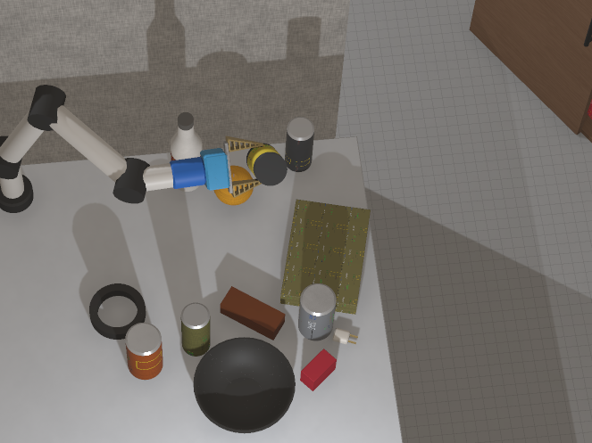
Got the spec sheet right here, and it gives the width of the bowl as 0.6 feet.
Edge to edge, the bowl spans 0.6 feet.
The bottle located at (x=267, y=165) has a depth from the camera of 11.5 feet.
